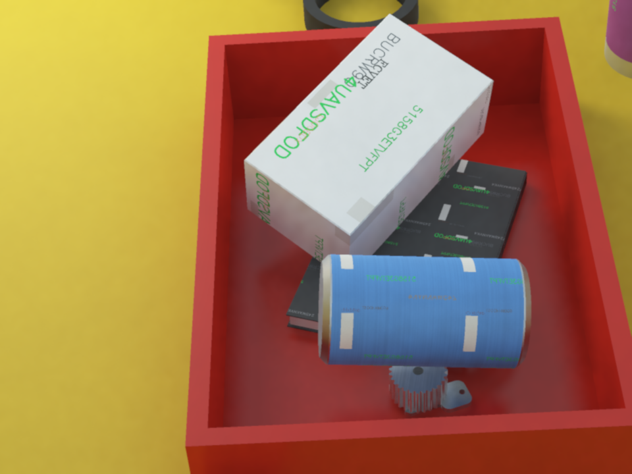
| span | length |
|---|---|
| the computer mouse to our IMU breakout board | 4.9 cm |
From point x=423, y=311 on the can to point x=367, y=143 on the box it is 15.6 cm.
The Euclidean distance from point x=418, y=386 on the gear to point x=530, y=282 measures 13.6 cm.
